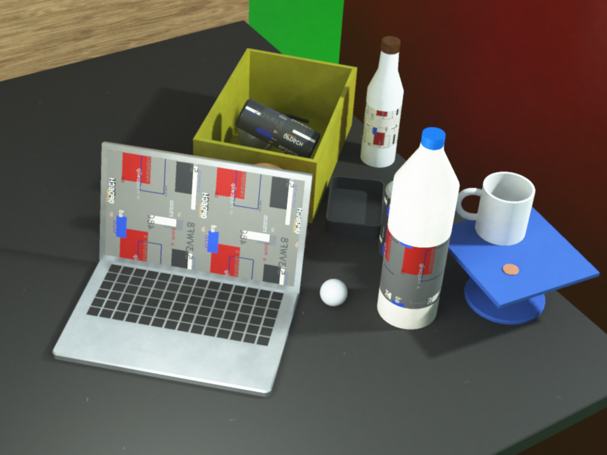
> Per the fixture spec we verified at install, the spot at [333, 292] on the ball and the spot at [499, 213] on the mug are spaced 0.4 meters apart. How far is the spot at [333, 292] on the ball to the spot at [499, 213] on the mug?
0.4 meters
